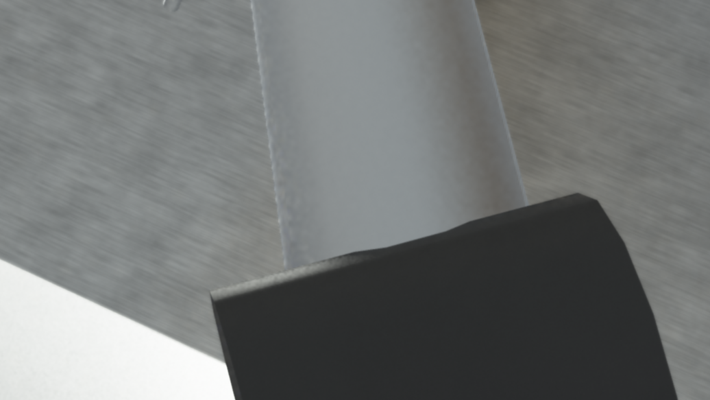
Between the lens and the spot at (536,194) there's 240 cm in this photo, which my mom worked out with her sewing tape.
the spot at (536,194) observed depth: 240 cm
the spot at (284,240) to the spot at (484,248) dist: 7.8 cm
